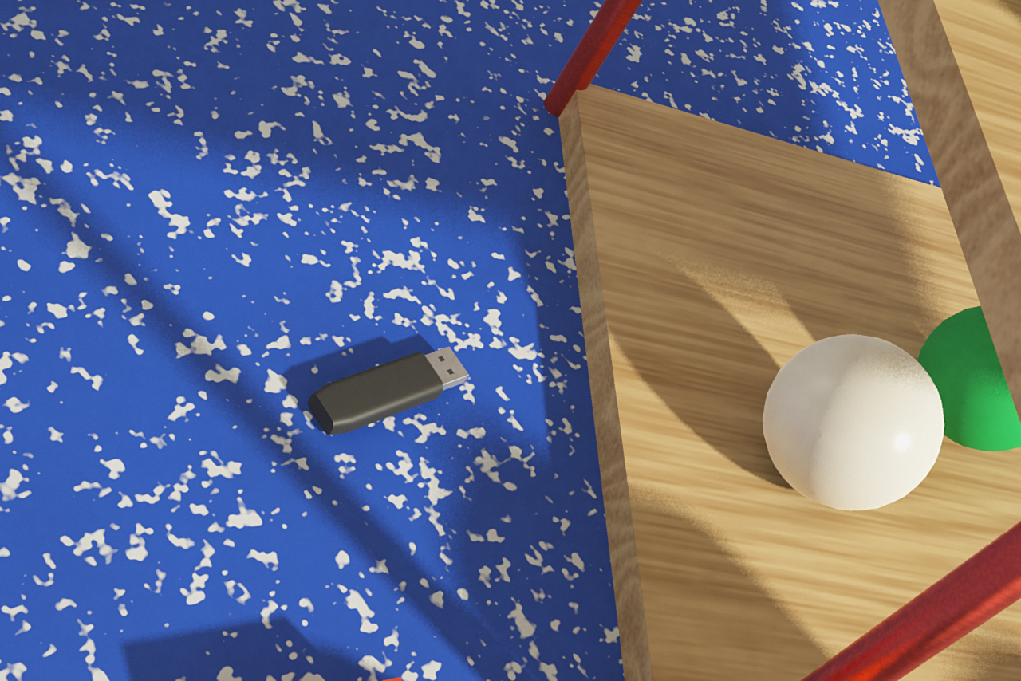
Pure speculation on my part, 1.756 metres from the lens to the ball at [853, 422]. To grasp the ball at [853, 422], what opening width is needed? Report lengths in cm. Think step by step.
Depth ~ 44.5 cm
Opposite edges: (789, 359), (916, 485)
Apparent span = sqrt((916 - 789)**2 + (485 - 359)**2) = 179 px
Focal length ~ 1410 px
Actual span = depth * apparent span / focal length = 44.5 * 179 / 1410 = 5.6 cm
